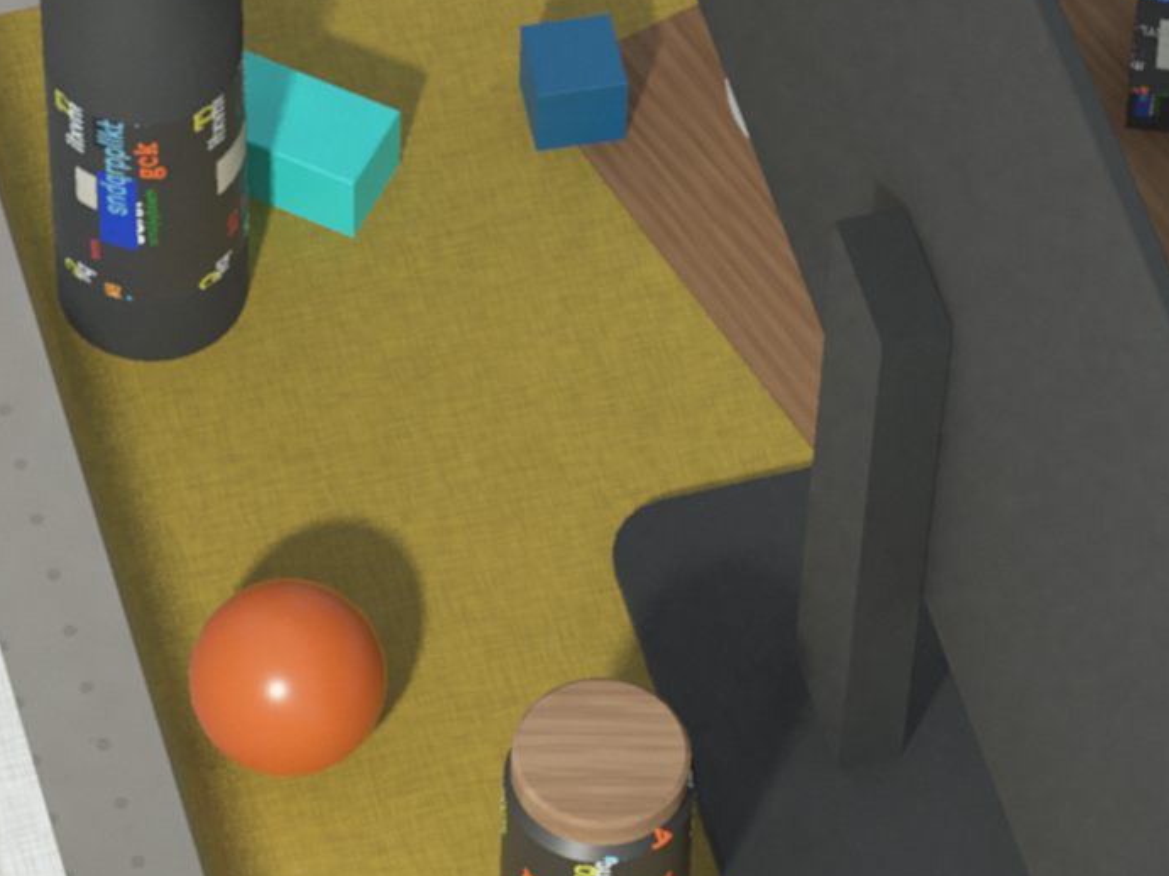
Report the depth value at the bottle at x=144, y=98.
The distance between the lens and the bottle at x=144, y=98 is 2.56 m.
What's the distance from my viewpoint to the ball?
The distance from the camera to the ball is 2.53 m.
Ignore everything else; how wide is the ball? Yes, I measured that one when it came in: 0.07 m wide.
The true width of the ball is 0.07 m.
